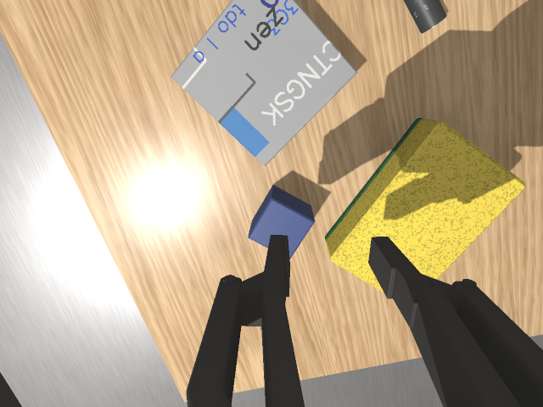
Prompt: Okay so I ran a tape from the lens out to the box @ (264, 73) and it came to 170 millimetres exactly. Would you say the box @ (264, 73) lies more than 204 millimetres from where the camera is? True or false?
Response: false

